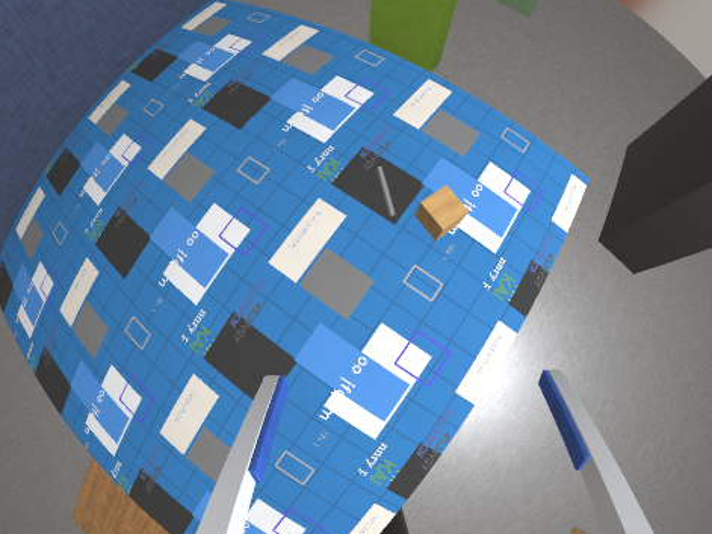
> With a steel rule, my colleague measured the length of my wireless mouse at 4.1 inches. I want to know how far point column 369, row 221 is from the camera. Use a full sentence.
The z-distance from the camera to point column 369, row 221 is 16.1 inches.
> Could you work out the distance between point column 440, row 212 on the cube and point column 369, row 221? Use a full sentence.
In the real scene, point column 440, row 212 on the cube and point column 369, row 221 are separated by 3.5 inches, point to point.
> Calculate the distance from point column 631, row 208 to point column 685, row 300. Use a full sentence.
In the real scene, point column 631, row 208 and point column 685, row 300 are separated by 33.2 inches, point to point.
